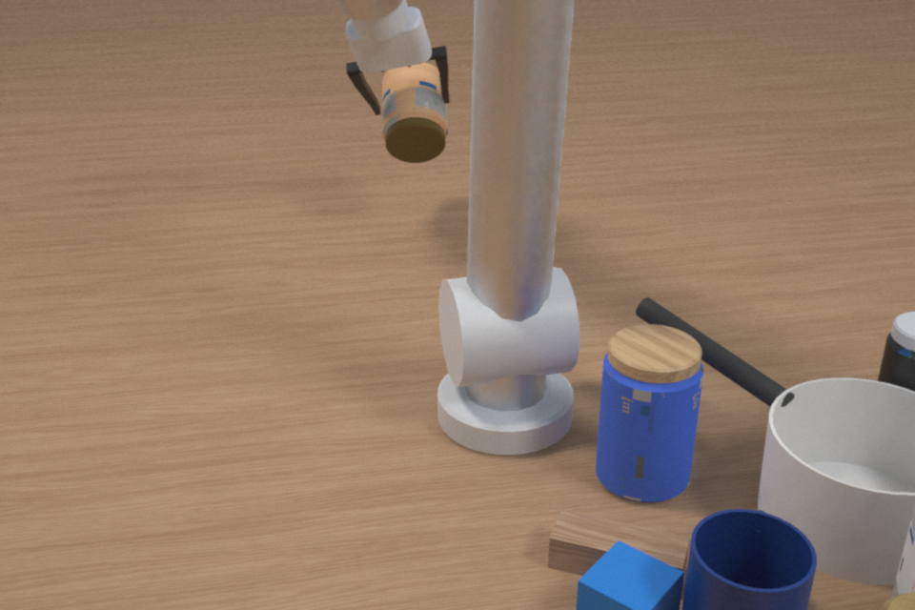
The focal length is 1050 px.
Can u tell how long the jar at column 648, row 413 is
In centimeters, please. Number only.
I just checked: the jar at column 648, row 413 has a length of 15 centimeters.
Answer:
15
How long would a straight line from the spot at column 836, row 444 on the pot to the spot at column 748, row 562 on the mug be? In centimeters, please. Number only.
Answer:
22.5
